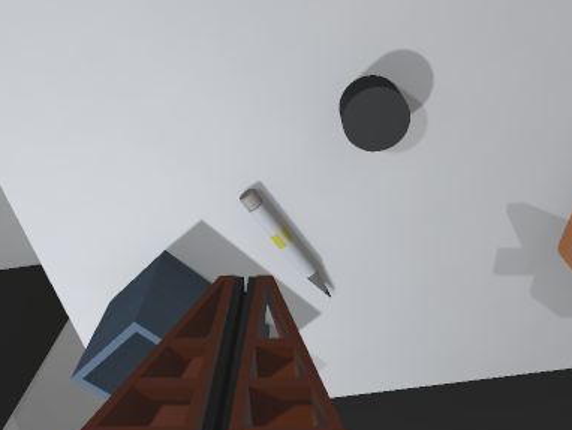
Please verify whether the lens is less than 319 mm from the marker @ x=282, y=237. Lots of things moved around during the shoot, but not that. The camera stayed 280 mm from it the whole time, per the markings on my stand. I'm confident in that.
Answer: Yes
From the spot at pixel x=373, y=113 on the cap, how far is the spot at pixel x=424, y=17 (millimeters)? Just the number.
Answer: 53
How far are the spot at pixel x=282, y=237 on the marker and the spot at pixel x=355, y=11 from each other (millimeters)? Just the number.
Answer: 130
